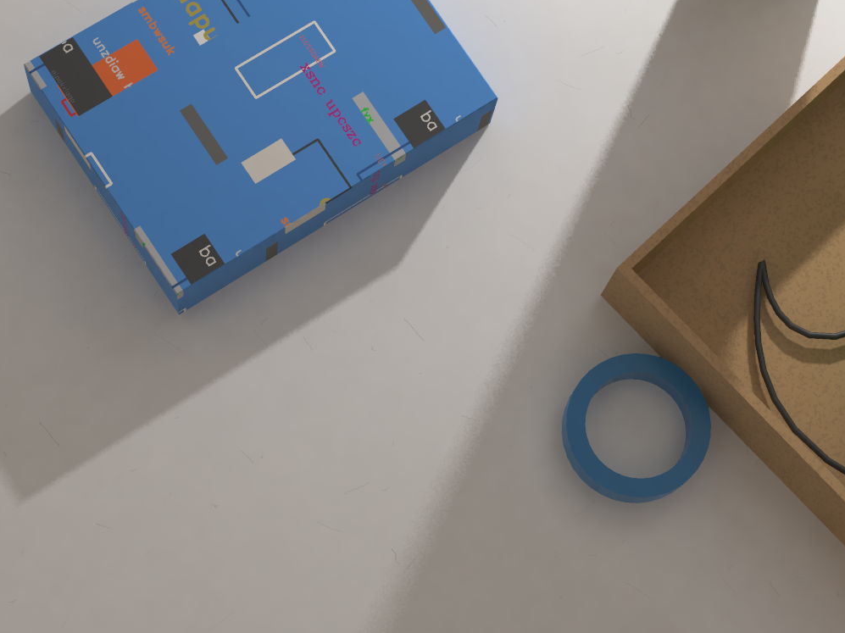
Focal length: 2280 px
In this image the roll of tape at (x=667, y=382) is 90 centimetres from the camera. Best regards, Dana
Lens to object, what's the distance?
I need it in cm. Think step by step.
Depth = 90.0 cm (as stated)
Answer: 90.0 cm
